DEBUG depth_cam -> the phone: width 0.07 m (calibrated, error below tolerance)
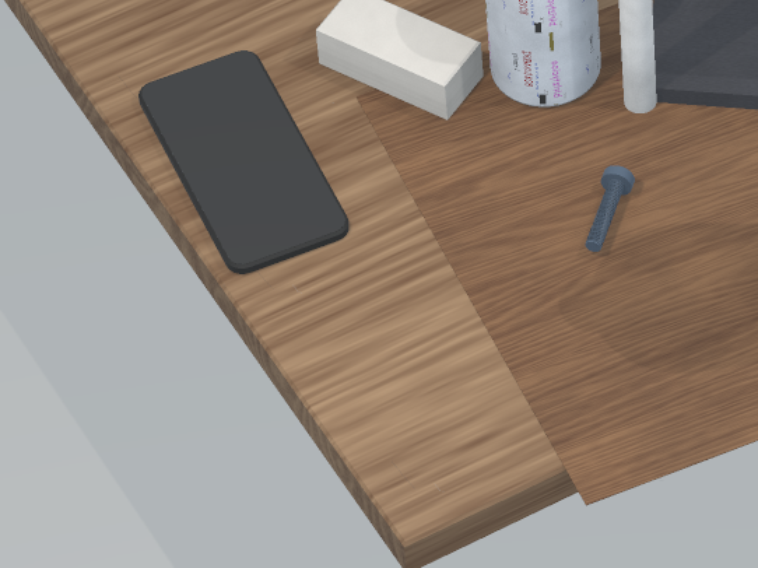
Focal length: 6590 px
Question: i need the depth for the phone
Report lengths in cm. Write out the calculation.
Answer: Real size ≈ 7.0 cm (from the question)
Edge pixels: (188, 191), (298, 132)
Size in the image = √((298 - 188)² + (191 - 132)²) = 125 px
Distance from the camera = focal length · real size / size in the image = 6590 · 7.0 / 125 = 369.0 cm
